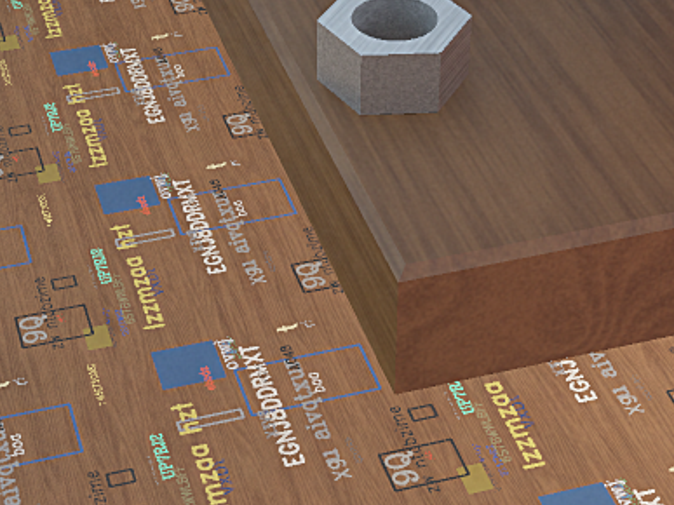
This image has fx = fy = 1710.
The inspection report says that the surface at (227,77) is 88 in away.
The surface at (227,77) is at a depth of 88 in.
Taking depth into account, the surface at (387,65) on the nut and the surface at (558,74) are 1.7 in apart.
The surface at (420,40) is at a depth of 14 in.
